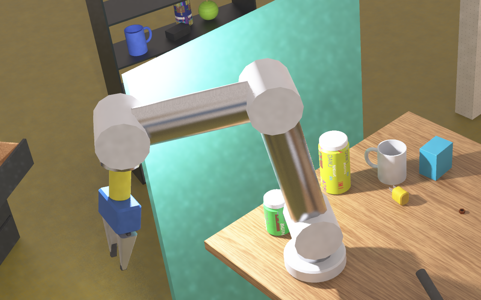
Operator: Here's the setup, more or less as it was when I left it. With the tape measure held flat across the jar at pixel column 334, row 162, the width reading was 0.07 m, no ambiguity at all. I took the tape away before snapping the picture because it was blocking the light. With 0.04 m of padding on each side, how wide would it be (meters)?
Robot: 0.15
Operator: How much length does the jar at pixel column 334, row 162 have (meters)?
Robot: 0.15
